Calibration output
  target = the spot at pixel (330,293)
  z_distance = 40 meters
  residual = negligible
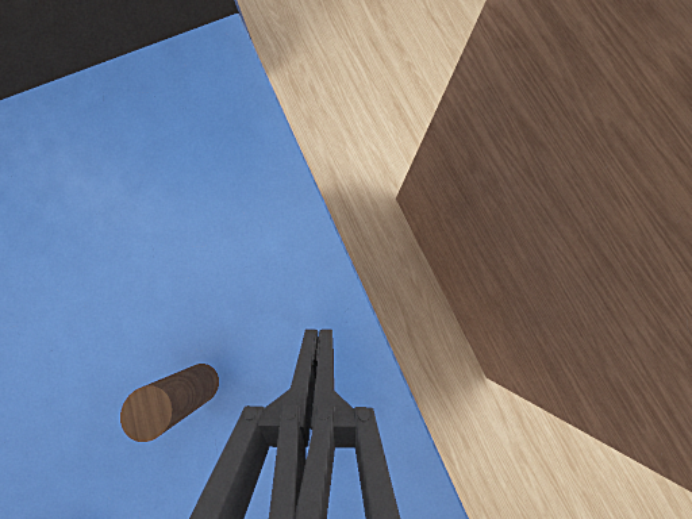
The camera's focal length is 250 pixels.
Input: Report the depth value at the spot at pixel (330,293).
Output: That 40 meters doesn't fit this picture. I'd estimate 0.209 meters.
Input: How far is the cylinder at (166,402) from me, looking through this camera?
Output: 0.146 meters
